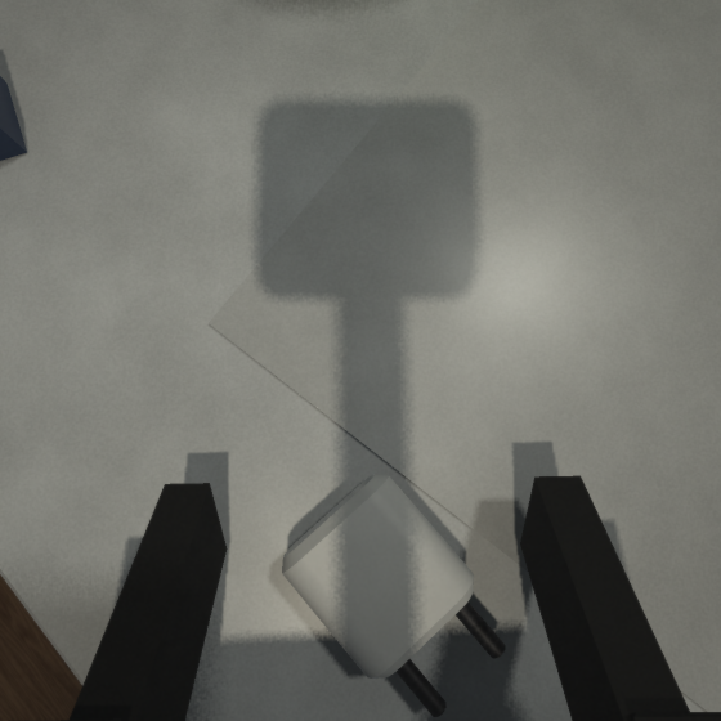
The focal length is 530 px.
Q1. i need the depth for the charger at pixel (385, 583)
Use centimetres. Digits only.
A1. 12

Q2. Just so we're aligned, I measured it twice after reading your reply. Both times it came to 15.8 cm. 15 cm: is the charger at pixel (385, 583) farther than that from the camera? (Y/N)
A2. Y.

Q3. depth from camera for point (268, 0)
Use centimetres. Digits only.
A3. 21

